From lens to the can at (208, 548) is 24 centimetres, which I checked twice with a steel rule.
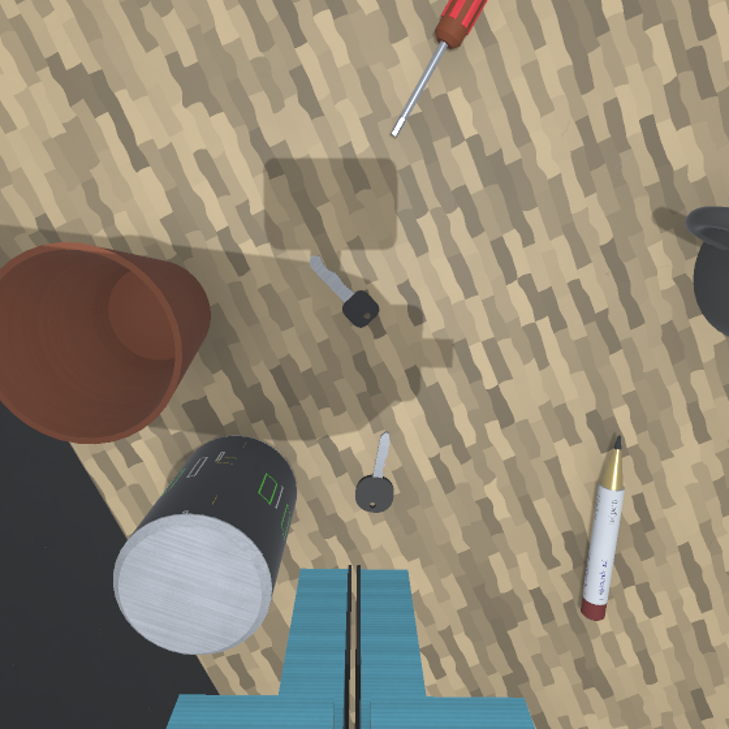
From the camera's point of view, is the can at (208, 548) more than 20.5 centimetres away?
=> yep
